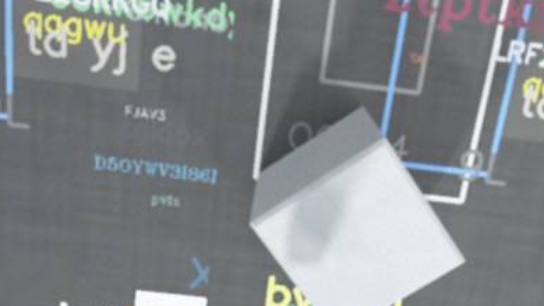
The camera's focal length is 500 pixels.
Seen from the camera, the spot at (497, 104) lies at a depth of 162 mm.
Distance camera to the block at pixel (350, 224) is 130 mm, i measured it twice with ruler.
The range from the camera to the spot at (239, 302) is 185 mm.
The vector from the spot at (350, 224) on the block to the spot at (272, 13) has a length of 70 mm.
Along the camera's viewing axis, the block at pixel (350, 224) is 130 mm out.
